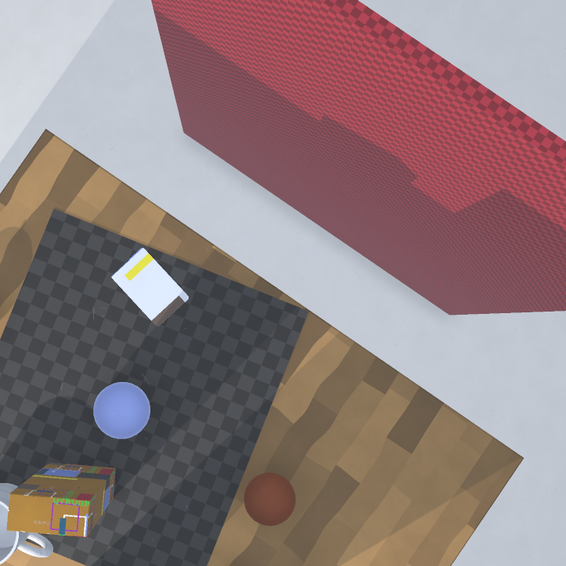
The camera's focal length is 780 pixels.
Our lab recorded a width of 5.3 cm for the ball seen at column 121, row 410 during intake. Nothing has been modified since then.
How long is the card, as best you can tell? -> ~7 cm
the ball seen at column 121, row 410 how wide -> 5.3 cm
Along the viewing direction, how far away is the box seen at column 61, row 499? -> ~64.8 cm
